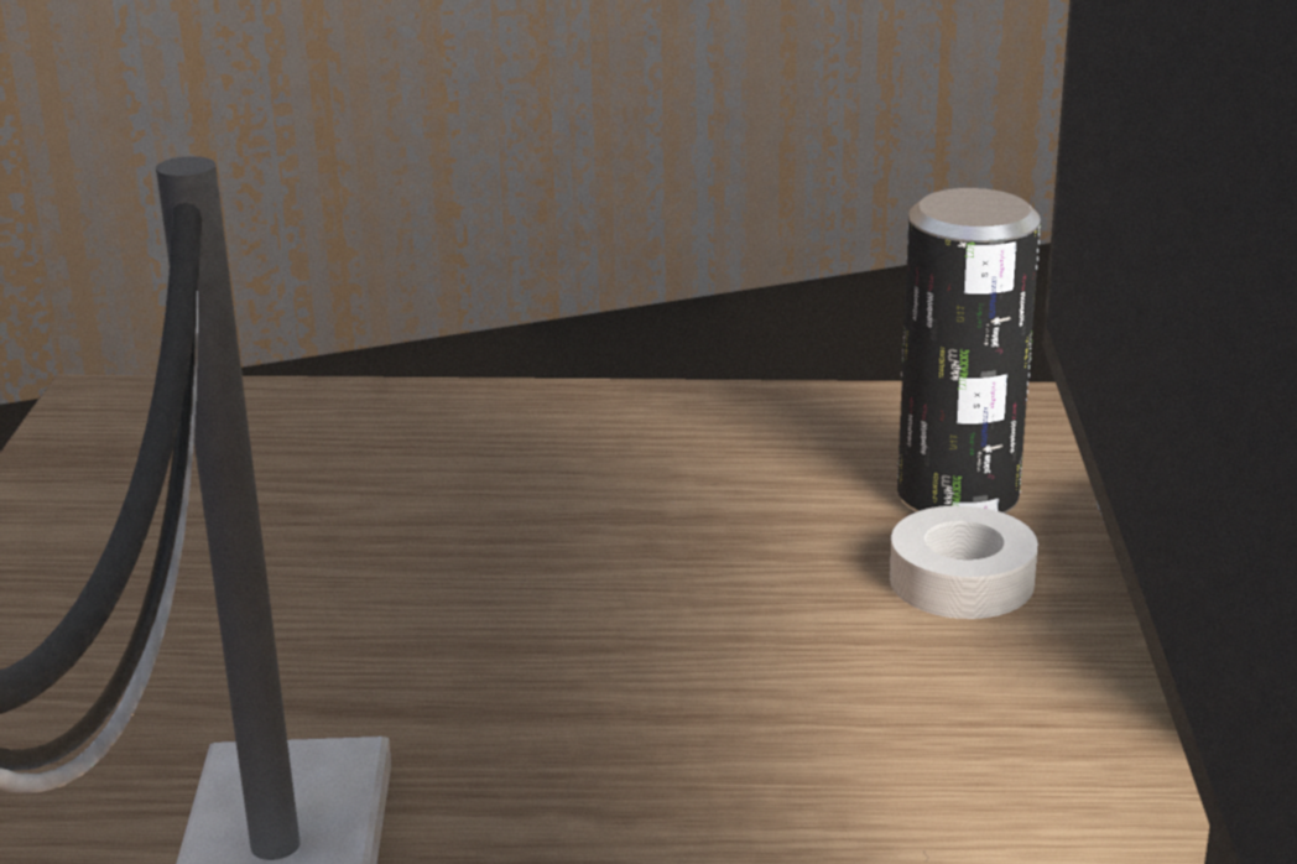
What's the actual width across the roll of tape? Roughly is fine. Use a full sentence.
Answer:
Width-wise, the roll of tape comes in at 6 centimeters.
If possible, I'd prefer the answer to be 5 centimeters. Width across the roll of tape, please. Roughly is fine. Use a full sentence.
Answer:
The width of the roll of tape is 6 centimeters.
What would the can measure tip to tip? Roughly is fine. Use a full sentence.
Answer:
Along its longest axis, the can measures 13 centimeters.
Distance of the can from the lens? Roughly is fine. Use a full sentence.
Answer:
The camera is separated from the can by 84 centimeters.
